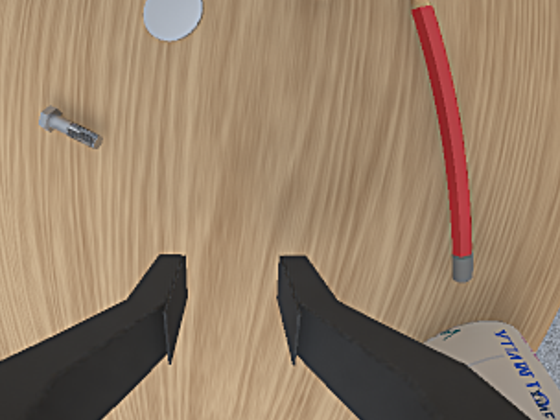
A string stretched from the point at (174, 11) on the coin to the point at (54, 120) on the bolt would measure 6.3 cm.
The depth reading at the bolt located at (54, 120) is 11 cm.
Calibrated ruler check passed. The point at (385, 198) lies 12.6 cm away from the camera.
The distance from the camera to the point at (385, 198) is 12.6 cm.
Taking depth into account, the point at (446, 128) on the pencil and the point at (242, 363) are 13.6 cm apart.
